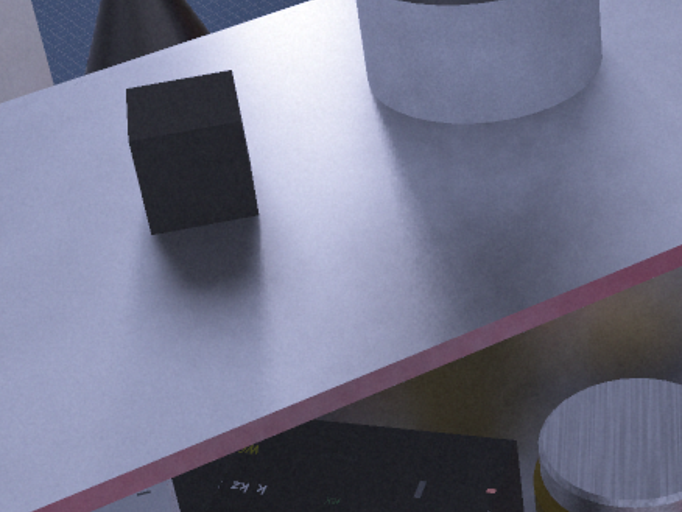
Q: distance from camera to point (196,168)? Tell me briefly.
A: The depth of point (196,168) is 48.2 centimeters.
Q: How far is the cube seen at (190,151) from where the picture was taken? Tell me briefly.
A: Measured from the camera, the cube seen at (190,151) is 47.9 centimeters away.
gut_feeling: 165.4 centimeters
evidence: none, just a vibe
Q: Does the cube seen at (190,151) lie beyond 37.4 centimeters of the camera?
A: Yep
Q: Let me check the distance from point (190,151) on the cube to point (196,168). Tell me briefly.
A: The straight-line distance between point (190,151) on the cube and point (196,168) is 0.6 centimeters.
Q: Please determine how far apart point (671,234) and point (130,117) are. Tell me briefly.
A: Between point (671,234) and point (130,117), the distance is 15.5 centimeters.
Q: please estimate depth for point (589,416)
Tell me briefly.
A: Seen from the camera, point (589,416) lies at a depth of 66.7 centimeters.
